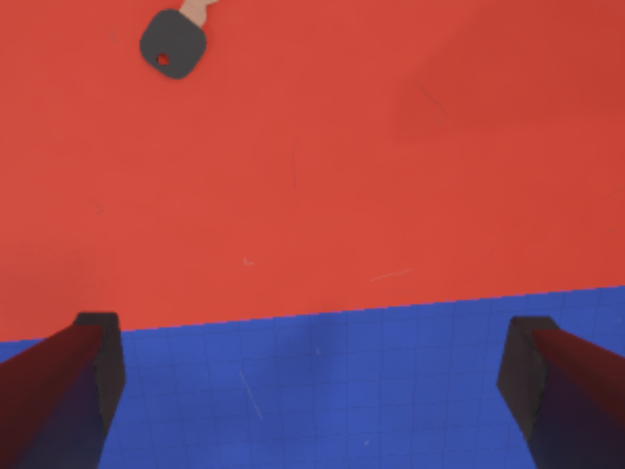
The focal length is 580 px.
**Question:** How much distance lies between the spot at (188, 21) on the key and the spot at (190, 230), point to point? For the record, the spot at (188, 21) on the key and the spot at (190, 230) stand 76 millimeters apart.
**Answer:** 76 millimeters

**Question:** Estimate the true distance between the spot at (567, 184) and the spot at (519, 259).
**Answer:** 34 millimeters

